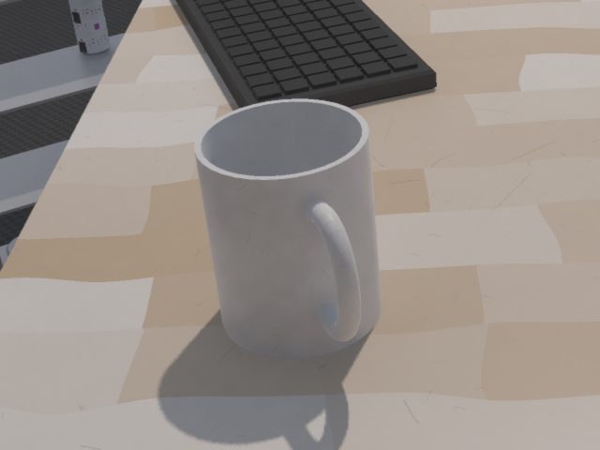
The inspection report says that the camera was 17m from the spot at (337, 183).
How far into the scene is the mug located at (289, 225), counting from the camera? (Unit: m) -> About 0.501m.
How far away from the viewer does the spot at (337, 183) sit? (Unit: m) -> It looks closer to 0.5m, so I'd double-check that 17m.
